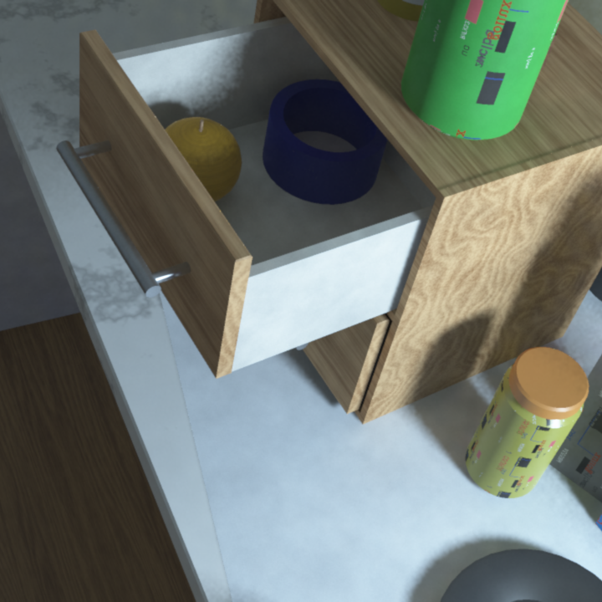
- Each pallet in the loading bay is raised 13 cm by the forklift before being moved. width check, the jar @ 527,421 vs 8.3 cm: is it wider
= No
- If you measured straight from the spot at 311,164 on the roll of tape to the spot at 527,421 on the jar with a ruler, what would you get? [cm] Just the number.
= 25.8
